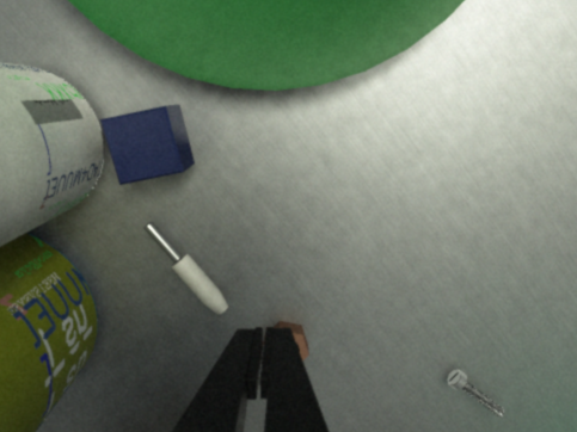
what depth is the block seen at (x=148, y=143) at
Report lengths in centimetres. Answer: 15.1
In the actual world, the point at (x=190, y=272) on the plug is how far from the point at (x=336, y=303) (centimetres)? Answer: 5.9
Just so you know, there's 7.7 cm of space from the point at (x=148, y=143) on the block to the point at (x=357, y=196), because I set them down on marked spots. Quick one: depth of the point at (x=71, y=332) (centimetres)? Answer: 16.2
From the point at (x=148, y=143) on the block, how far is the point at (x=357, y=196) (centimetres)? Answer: 7.7
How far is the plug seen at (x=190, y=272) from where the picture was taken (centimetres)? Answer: 17.6
